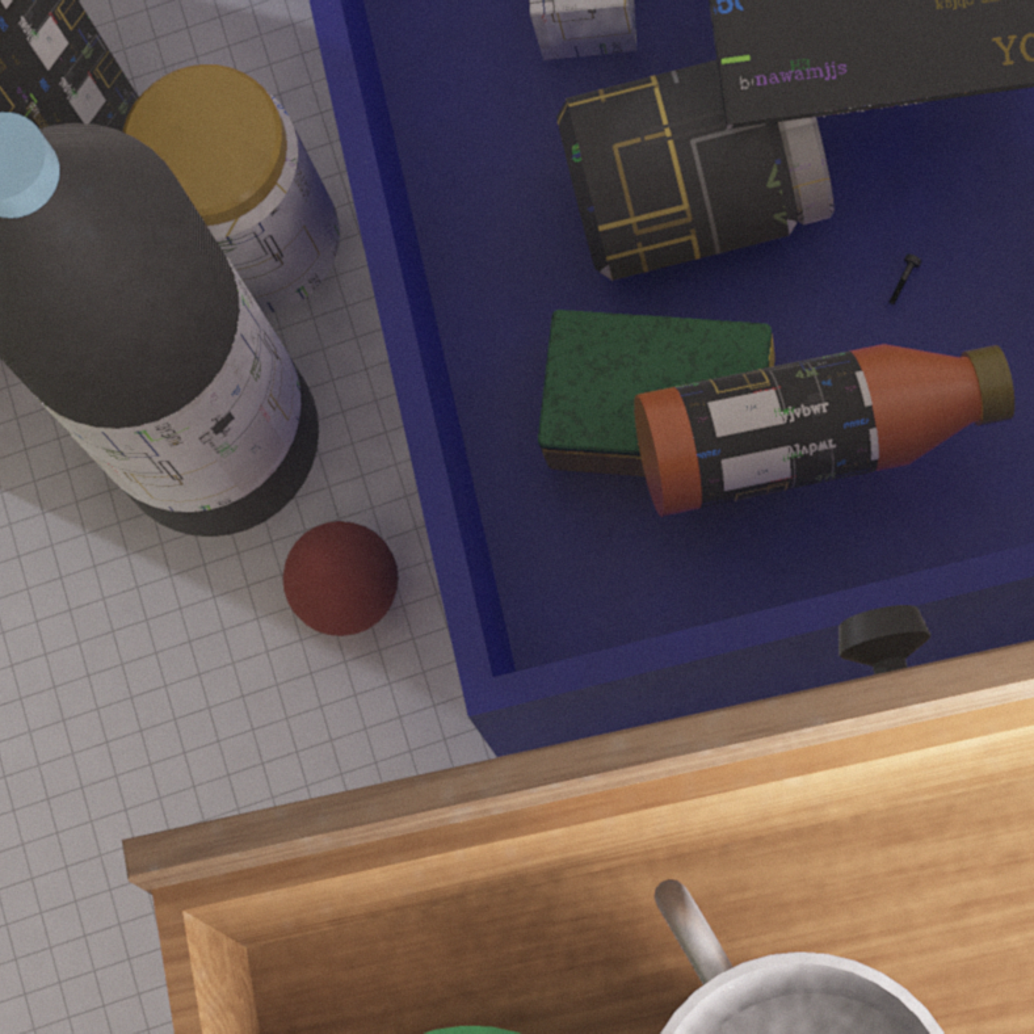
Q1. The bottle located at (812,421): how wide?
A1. I'd say 0.047 m.

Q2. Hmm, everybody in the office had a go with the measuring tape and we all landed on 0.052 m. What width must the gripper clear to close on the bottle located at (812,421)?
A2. Based on your figure, 0.052 m.

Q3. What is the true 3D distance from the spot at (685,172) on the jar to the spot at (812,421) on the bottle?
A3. 0.13 m

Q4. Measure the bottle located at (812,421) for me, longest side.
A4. 0.163 m end to end.

